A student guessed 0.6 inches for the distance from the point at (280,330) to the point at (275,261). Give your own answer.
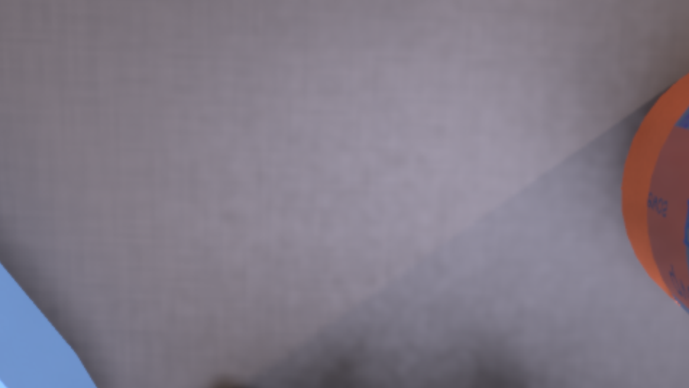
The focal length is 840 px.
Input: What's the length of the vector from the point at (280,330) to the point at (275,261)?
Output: Approx. 0.5 inches.
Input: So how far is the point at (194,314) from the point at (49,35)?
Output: Approx. 2 inches.
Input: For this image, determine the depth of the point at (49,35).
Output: Approx. 5.4 inches.
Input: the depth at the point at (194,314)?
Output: Approx. 5.7 inches.
